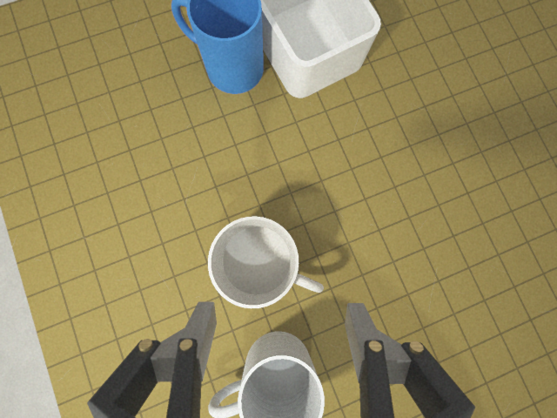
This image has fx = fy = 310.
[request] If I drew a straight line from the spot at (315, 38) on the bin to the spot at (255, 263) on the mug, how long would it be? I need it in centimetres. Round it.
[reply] ~33 centimetres
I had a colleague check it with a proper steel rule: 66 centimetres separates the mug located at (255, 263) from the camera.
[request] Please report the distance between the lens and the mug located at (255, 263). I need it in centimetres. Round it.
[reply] 66 centimetres
